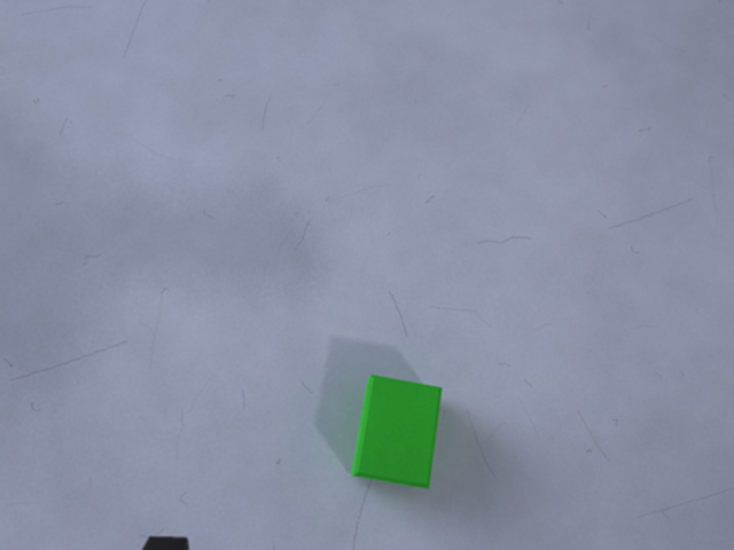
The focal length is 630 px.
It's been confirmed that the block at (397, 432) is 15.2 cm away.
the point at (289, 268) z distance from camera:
18 cm.
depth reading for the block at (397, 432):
15.2 cm.
